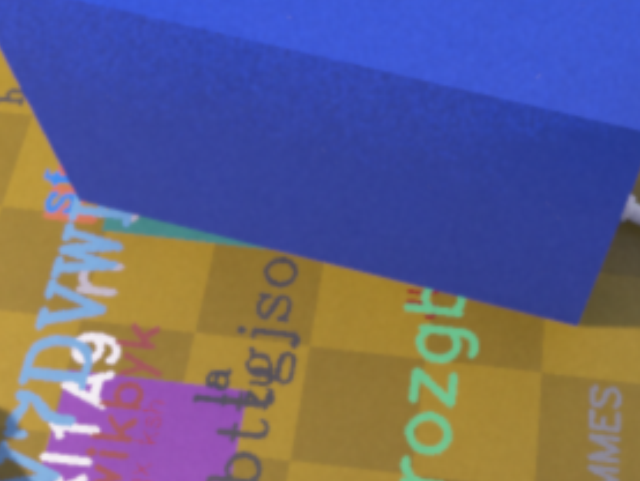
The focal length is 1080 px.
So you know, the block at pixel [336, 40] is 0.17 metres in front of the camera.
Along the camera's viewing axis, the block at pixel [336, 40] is 0.17 metres out.
